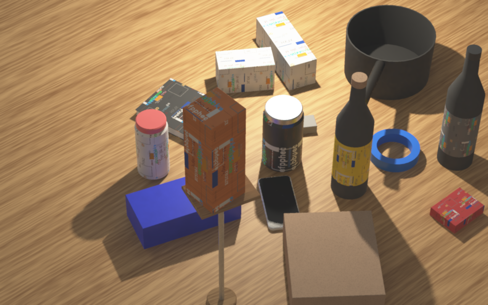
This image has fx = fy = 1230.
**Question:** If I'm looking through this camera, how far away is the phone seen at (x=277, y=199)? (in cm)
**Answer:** 253

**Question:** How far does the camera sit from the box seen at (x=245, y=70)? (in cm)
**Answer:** 273

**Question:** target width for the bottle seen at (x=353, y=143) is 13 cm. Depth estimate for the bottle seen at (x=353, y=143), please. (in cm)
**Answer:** 243

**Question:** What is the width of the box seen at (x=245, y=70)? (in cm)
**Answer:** 13

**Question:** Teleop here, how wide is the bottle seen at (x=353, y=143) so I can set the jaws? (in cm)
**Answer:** 7

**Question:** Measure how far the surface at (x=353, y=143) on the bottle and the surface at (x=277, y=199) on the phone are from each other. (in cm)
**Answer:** 21

